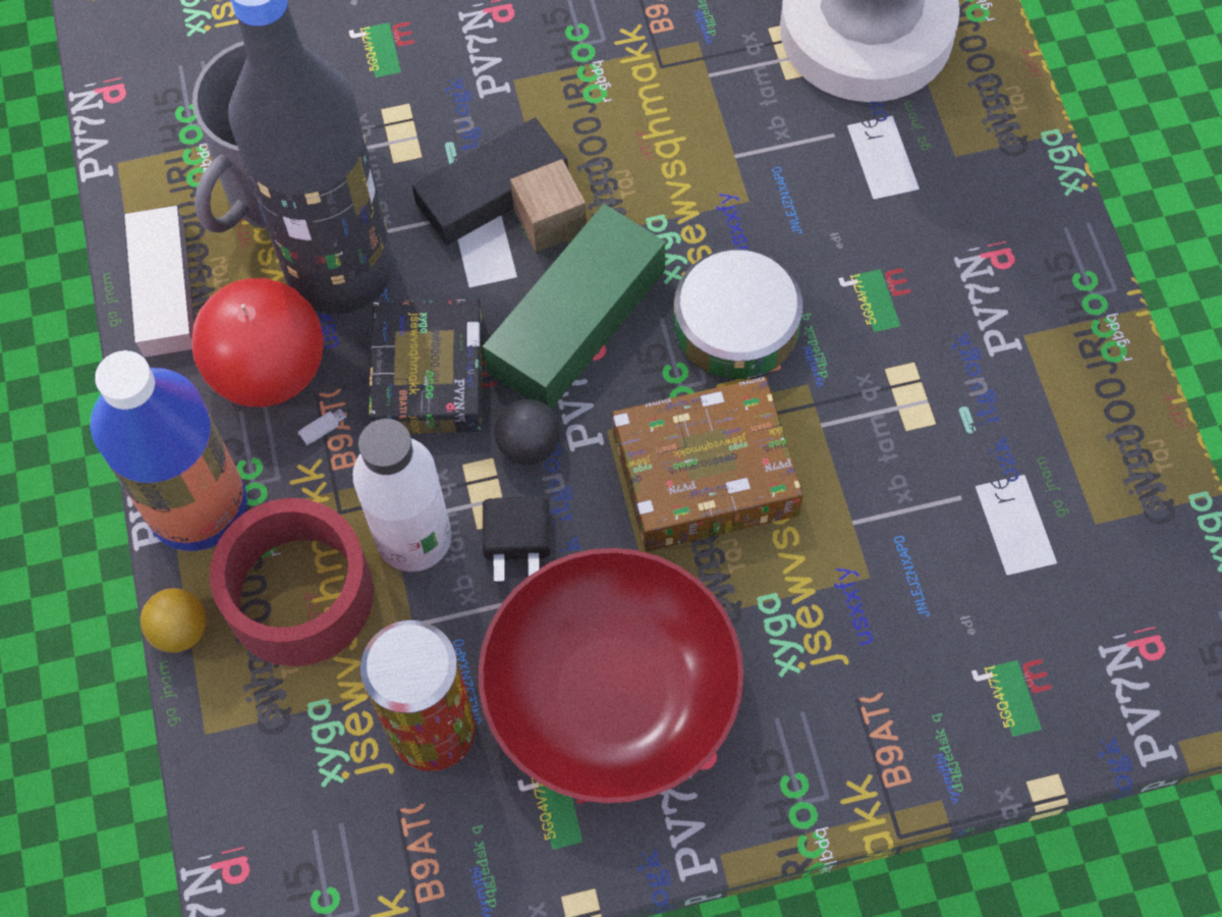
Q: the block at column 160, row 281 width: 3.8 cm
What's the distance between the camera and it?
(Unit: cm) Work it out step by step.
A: Physical size ≈ 3.8 cm (given)
Endpoints: (132, 284), (189, 278)
Apparent size = √((189 − 132)² + (284 − 278)²) = 57 px
Focal length ≈ 1820 px
Distance from the camera = focal length × physical size ÷ apparent size = 1820 × 3.8 ÷ 57 = 121.3 cm
